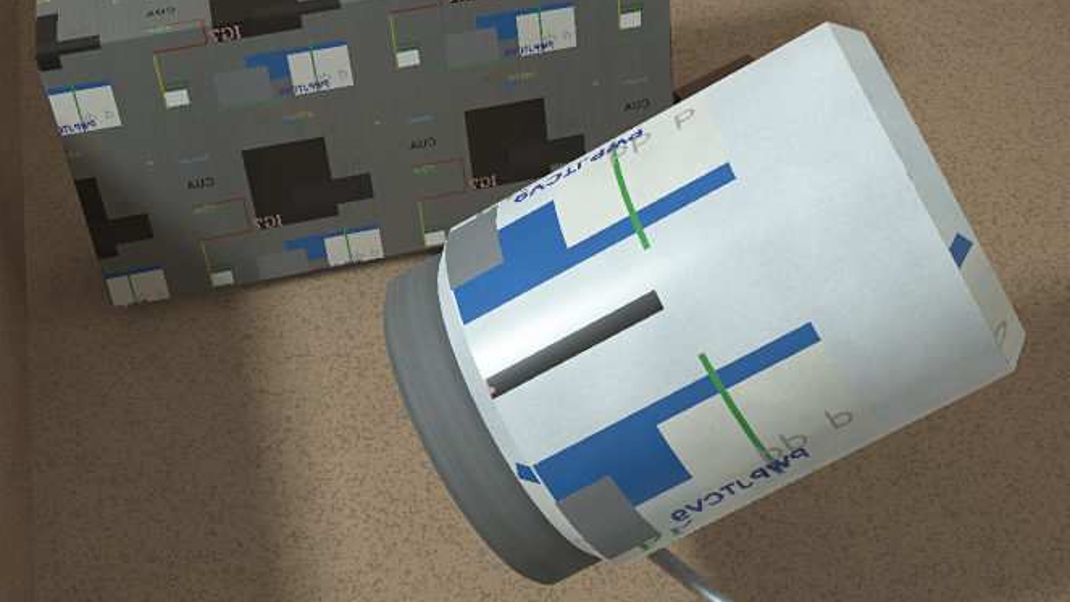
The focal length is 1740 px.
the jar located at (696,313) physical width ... 8.5 cm.
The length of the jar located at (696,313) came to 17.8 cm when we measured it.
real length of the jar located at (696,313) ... 17.8 cm.
